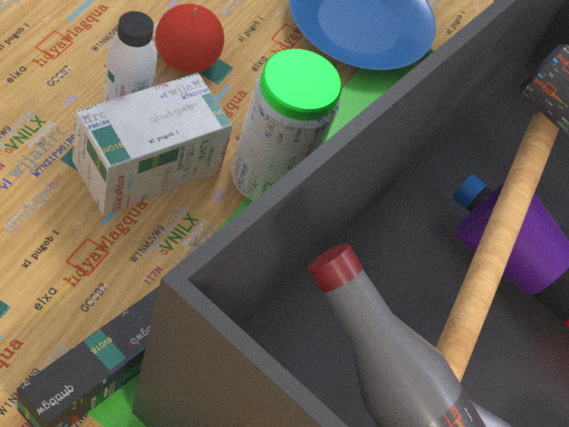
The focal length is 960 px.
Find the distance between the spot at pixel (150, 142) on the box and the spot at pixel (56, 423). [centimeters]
24.6 centimeters.
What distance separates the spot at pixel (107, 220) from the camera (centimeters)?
85.3 centimeters.
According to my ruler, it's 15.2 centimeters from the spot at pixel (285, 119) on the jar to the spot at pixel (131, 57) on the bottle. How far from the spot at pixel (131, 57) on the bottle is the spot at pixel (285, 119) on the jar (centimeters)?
15.2 centimeters.
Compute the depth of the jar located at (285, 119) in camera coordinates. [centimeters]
78.8 centimeters.
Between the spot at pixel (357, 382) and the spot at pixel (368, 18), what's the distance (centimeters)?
43.1 centimeters.
